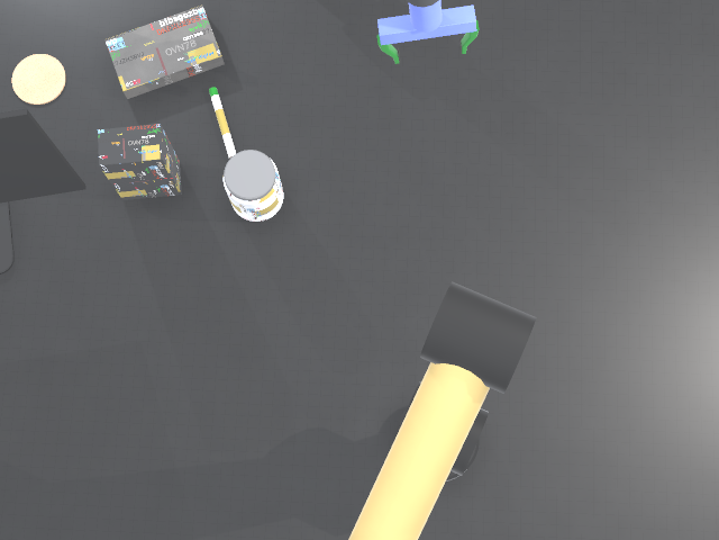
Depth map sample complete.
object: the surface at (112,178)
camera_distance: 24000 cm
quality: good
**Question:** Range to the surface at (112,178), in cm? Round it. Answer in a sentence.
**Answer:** 24000 cm can't be right. It looks like about 190 cm.

